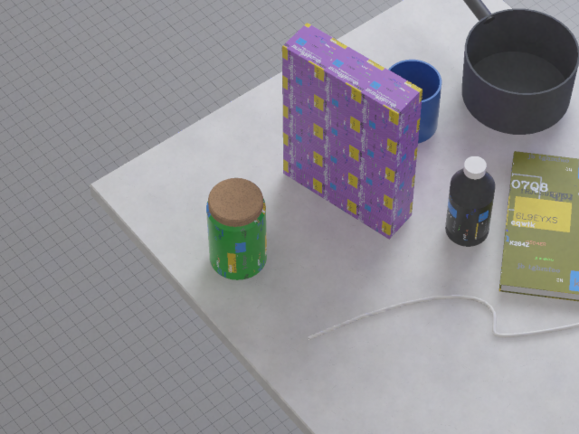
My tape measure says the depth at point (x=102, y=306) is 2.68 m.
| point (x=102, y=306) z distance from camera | 2.68 m |
